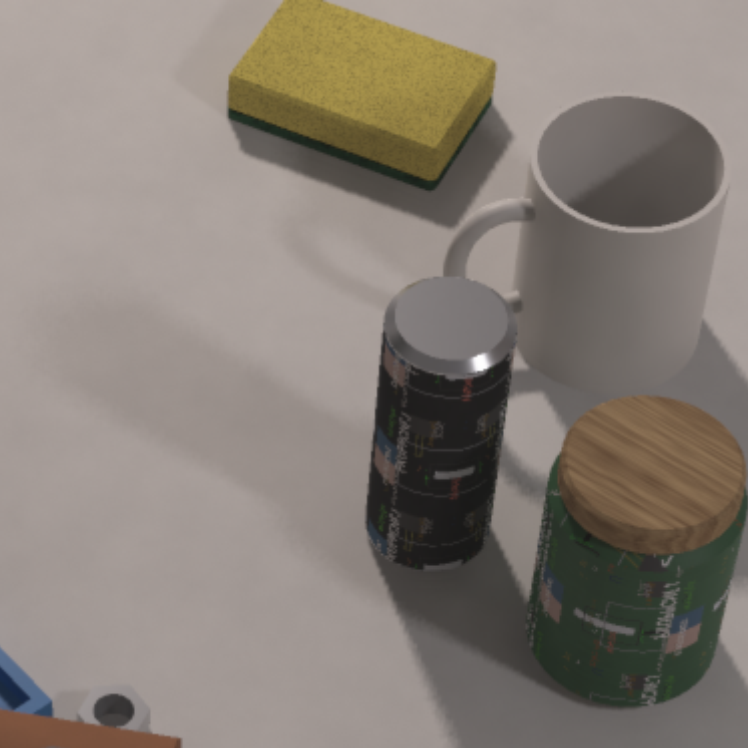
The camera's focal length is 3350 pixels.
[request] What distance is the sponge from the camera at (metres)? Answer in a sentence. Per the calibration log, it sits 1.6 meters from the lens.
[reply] The camera is 1.6 meters from the sponge.
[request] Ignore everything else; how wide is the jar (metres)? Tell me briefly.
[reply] 0.08 meters wide.
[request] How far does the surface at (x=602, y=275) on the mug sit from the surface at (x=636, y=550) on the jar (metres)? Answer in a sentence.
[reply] It comes to 0.18 meters.
